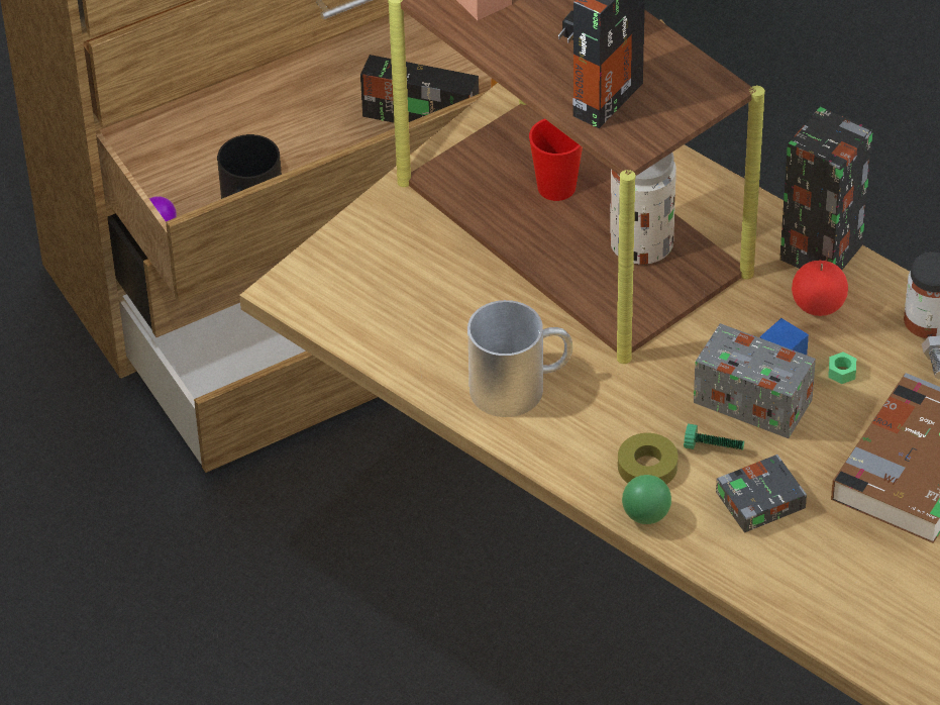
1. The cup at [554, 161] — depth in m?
4.18 m
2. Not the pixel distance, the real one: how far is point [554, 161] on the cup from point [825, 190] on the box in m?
0.35 m
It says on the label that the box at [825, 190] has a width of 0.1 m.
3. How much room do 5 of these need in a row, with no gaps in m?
0.5 m
